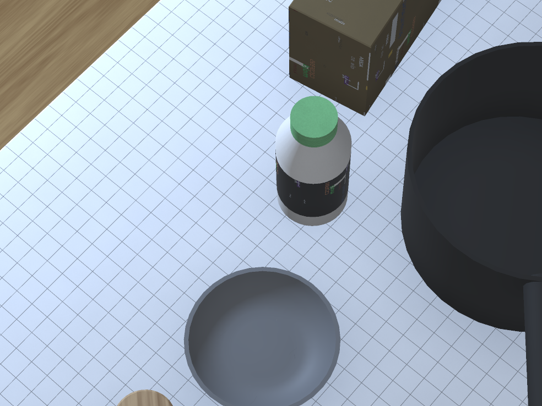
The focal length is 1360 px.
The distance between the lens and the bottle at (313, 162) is 86.6 centimeters.
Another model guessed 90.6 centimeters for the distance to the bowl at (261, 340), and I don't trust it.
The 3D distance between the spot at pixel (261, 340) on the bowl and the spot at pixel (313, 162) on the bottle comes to 12.7 centimeters.
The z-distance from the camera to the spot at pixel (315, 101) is 85.7 centimeters.
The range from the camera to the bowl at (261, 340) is 90.3 centimeters.
